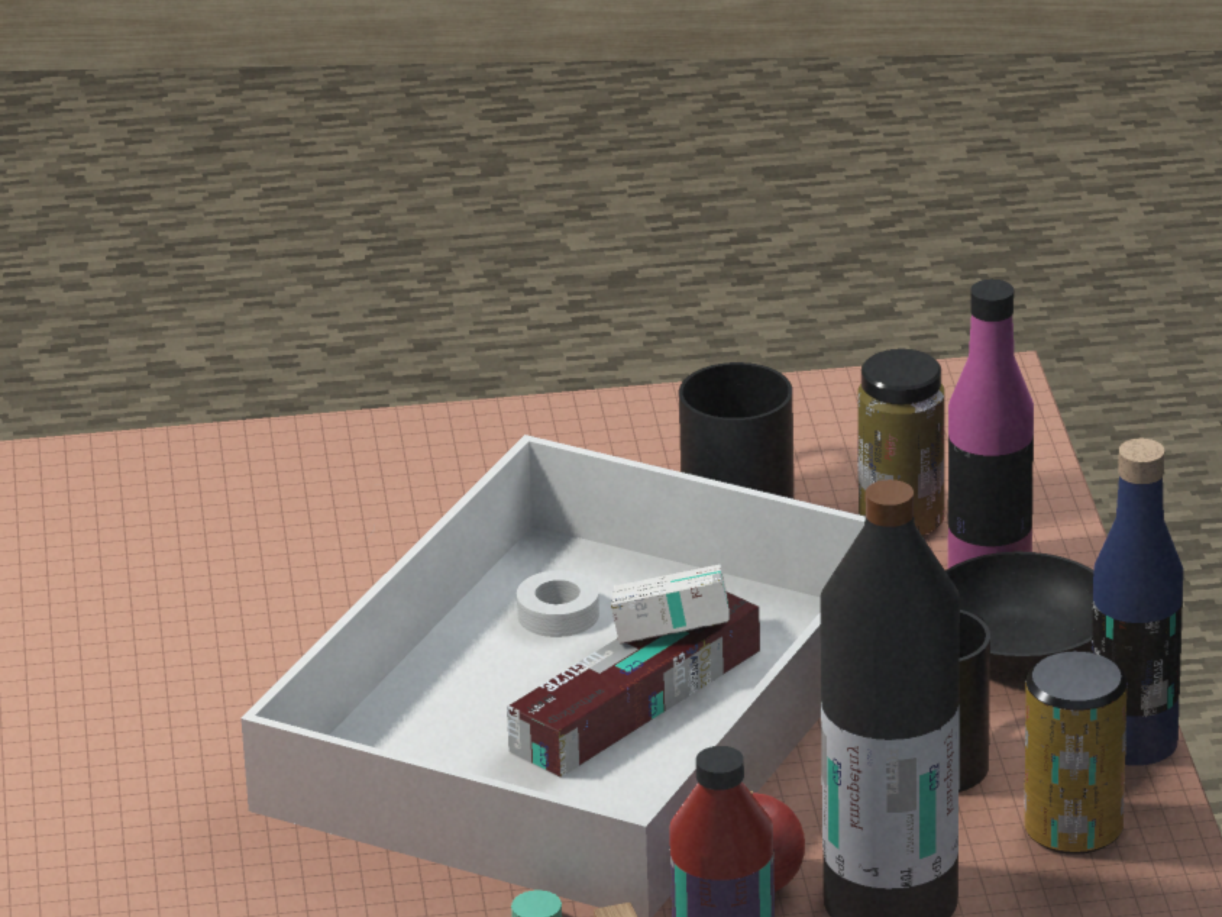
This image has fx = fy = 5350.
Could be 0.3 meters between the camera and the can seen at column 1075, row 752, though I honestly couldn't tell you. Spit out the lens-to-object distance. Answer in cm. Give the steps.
Physical size ≈ 6.4 cm
Opposite edges: (1025, 751), (1124, 754)
Apparent size = √((1124 - 1025)² + (754 - 751)²) = 99 px
Distance = focal length · physical size / apparent size = 5350 · 6.4 / 99 = 345.9 cm
